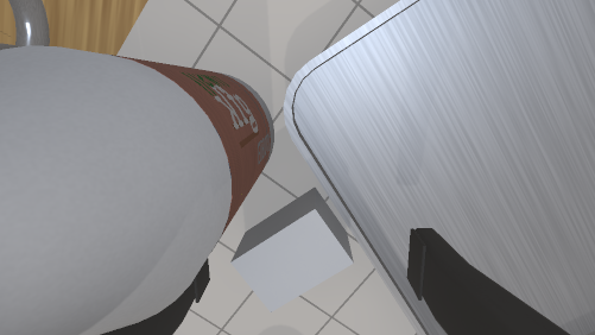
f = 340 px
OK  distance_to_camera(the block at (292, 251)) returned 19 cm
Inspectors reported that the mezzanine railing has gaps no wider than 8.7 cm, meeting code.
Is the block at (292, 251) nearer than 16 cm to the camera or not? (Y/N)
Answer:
N
